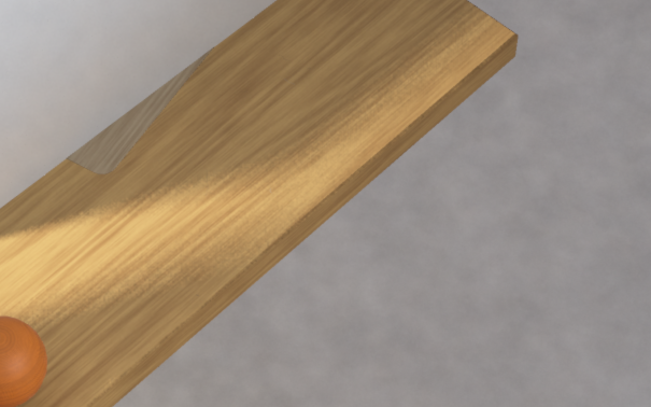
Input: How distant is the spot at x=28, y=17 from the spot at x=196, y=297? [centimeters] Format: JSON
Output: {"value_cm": 24}
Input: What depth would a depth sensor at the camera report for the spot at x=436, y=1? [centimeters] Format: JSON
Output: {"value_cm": 208}
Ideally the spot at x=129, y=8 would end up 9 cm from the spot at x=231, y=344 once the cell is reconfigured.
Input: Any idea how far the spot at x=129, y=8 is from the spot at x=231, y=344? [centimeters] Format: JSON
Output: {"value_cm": 83}
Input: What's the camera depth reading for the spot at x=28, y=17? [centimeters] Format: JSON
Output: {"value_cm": 182}
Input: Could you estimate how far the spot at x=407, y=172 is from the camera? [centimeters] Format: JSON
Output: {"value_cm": 283}
